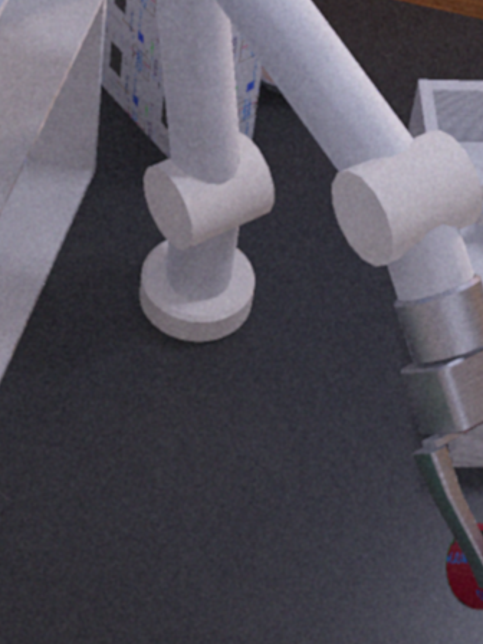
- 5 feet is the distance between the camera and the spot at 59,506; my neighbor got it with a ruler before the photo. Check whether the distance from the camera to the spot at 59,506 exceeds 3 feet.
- Yes
